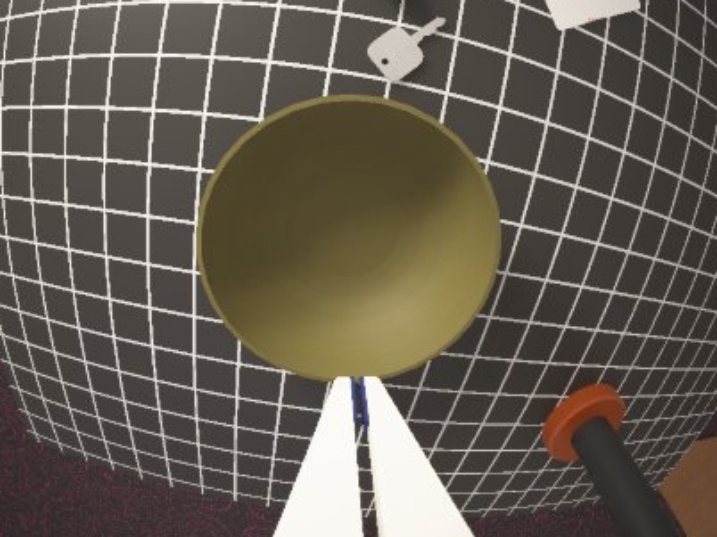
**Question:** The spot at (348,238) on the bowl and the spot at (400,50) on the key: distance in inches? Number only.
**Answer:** 4.7

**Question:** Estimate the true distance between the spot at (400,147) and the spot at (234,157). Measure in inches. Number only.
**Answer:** 3.6

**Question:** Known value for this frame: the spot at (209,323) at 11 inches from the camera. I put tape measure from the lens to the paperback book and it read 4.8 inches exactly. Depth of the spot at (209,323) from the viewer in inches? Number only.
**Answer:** 11

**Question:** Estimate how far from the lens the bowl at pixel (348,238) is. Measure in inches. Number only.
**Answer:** 10

